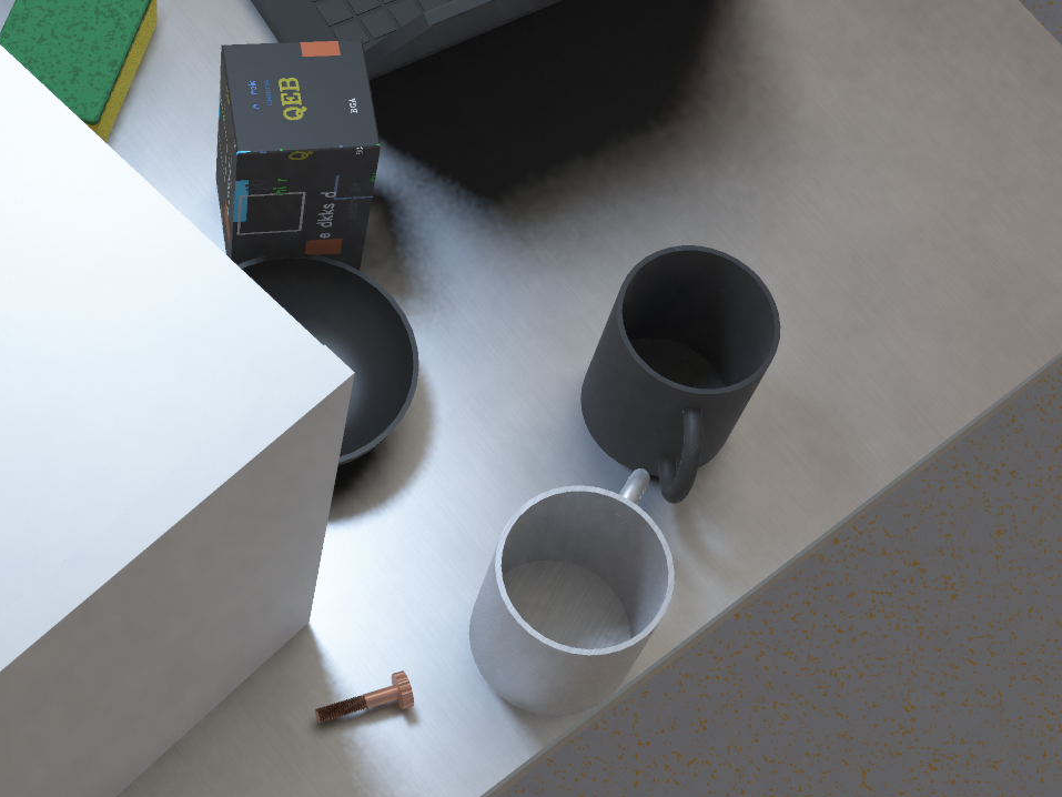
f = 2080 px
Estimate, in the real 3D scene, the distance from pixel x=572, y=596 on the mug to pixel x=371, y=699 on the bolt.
about 125mm

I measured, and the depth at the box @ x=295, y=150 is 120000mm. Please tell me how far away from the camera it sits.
That 120000mm doesn't fit this picture. I'd estimate 1051mm.

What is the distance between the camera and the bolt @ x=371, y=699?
about 1065mm

